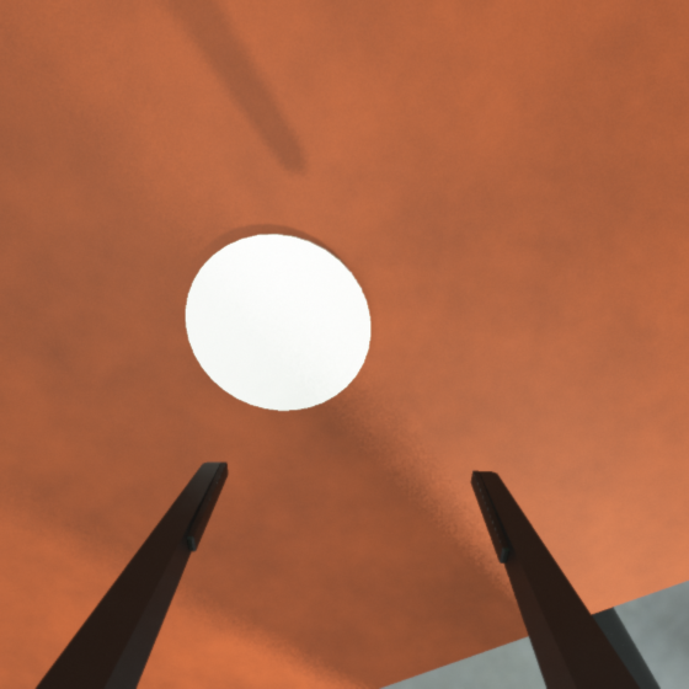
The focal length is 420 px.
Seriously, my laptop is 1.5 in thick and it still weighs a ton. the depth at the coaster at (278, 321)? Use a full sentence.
The depth of the coaster at (278, 321) is 7.8 in.
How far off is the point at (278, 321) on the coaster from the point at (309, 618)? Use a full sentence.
The direct distance between the point at (278, 321) on the coaster and the point at (309, 618) works out to 8.4 in.
